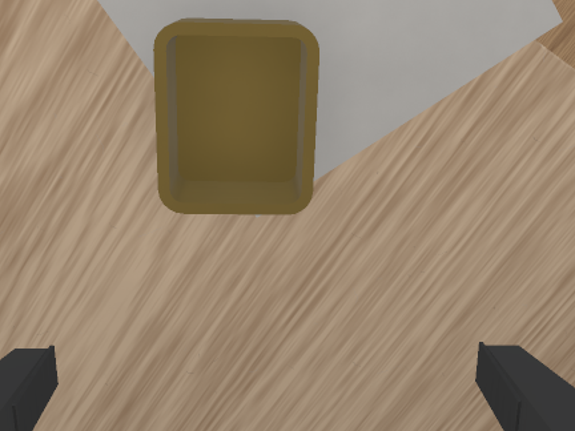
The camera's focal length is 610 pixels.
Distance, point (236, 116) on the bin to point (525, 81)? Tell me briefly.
About 20.7cm apart.
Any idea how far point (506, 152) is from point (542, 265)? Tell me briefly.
10cm or so.
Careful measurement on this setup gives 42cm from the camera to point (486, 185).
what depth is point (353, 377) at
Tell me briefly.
46.9cm.
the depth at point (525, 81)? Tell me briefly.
39.6cm.
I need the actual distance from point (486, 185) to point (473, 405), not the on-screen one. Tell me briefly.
17.9cm
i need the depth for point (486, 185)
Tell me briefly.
The camera is 42cm from point (486, 185).
